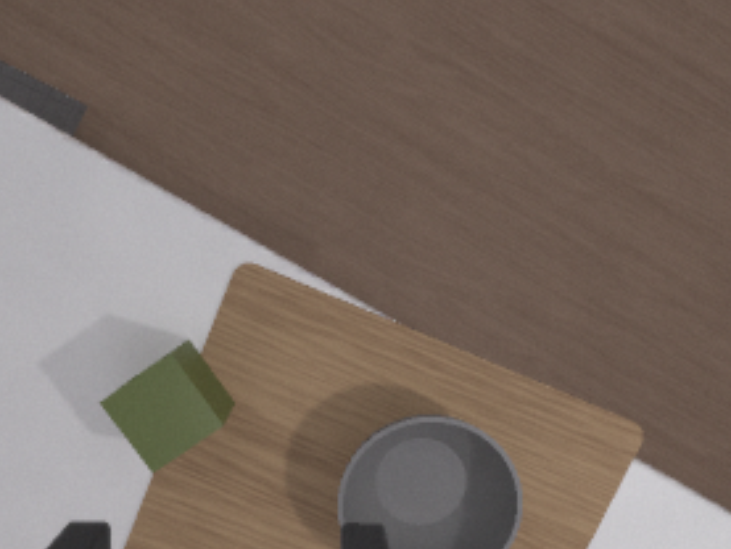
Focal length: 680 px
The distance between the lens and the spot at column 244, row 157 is 1082 mm.
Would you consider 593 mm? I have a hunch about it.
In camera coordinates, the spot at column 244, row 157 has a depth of 1082 mm.
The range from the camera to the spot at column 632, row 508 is 432 mm.
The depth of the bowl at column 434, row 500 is 418 mm.
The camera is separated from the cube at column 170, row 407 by 360 mm.
